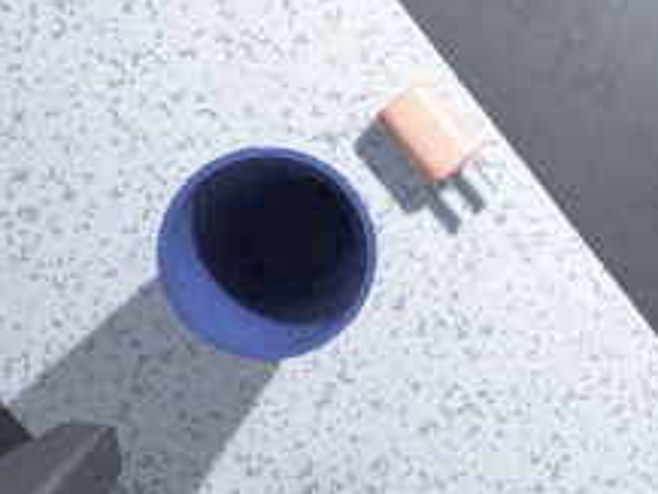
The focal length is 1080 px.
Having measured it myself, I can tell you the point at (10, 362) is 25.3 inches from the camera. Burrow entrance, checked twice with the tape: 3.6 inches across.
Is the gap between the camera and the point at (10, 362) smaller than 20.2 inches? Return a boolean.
False

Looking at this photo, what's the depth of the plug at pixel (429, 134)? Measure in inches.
23.1 inches

